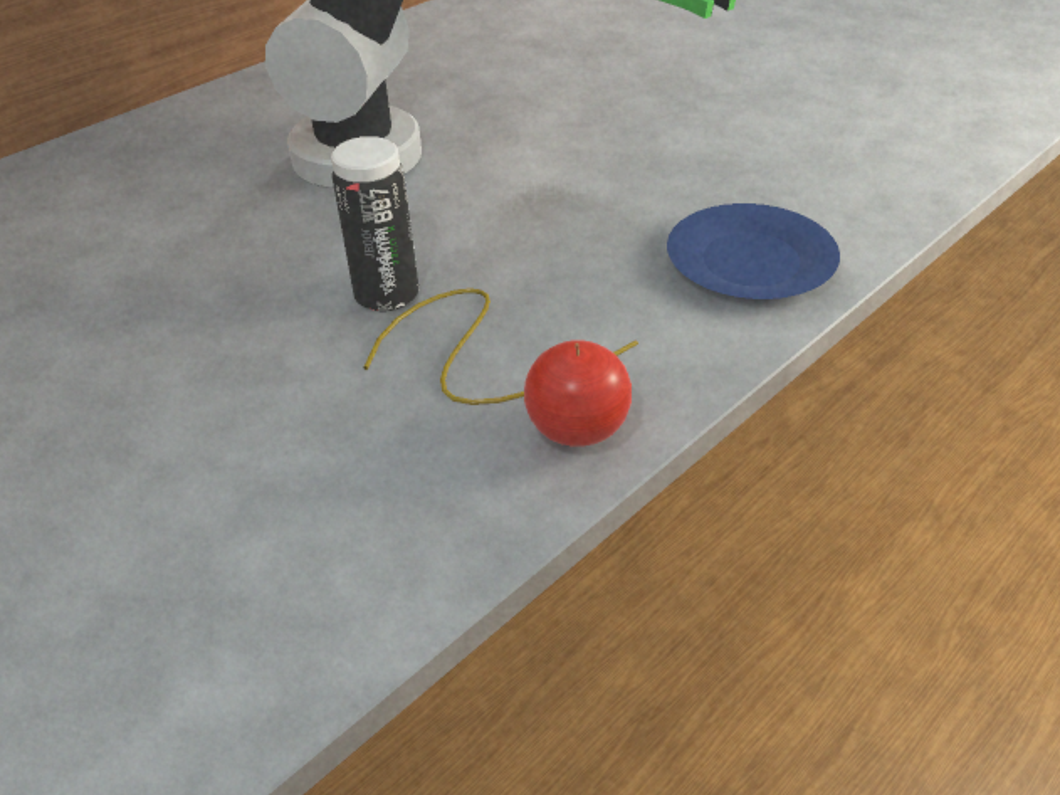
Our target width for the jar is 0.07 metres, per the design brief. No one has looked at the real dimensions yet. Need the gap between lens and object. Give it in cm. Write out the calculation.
True size ~ 5.9 cm
Edges: (341, 228), (409, 219)
Size in the image = sqrt((409 - 341)**2 + (228 - 219)**2) = 69 px
Focal length ~ 1030 px
Depth = focal length * true size / size in the image = 1030 * 5.9 / 69 = 88.1 cm
